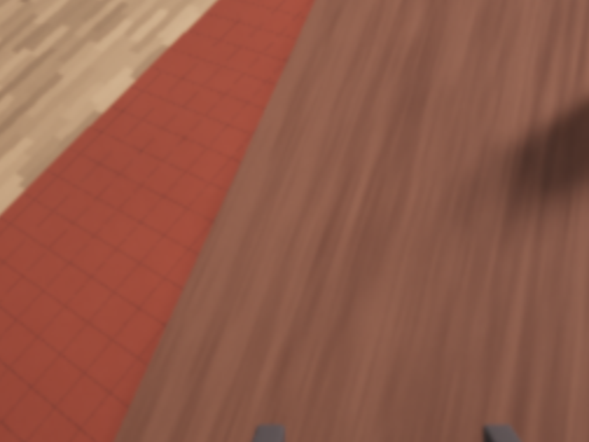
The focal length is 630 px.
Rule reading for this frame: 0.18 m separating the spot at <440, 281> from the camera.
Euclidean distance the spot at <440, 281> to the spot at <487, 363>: 0.028 m
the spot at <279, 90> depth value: 0.248 m
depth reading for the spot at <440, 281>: 0.18 m
